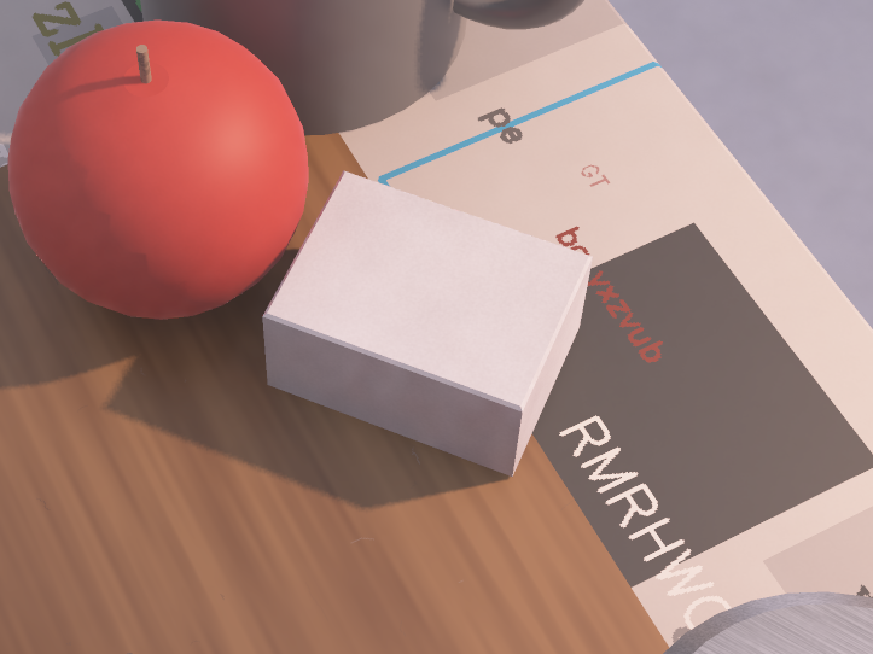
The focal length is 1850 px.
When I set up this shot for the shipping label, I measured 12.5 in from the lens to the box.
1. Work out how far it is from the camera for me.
12.5 in.
